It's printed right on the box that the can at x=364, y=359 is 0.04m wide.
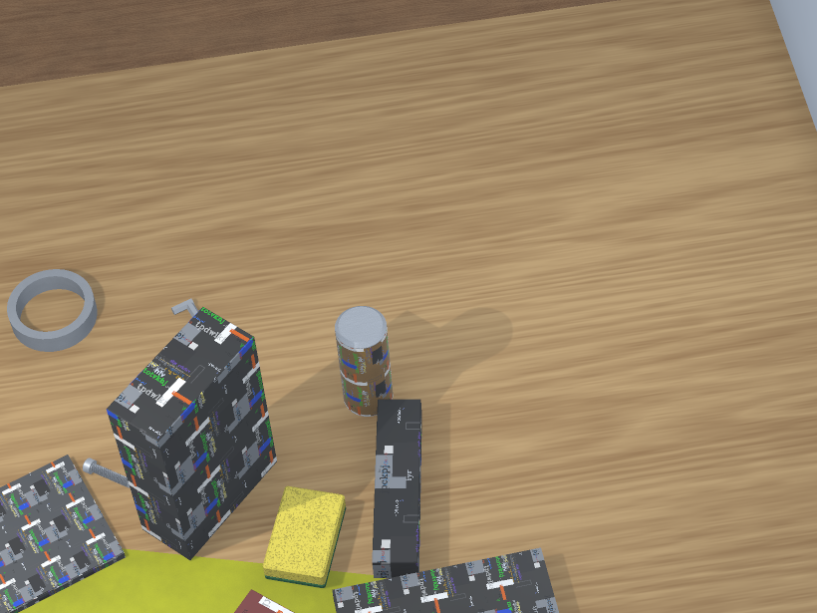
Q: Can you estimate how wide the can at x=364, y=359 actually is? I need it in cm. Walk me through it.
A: Actual size = 4.0 cm (given)
Answer: 4.0 cm
